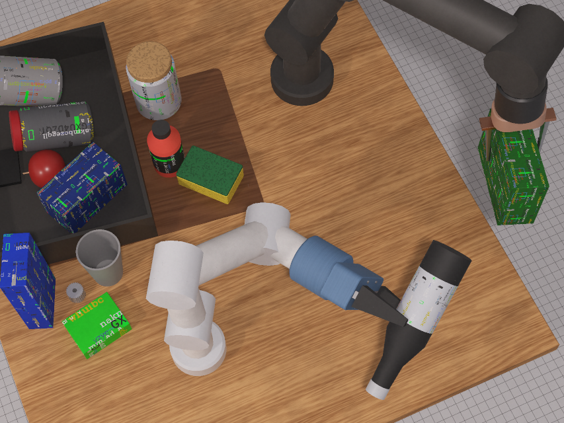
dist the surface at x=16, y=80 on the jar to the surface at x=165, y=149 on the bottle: 27 centimetres
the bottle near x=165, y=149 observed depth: 179 centimetres
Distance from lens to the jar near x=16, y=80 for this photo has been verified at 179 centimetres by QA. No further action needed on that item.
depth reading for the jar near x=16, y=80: 179 centimetres
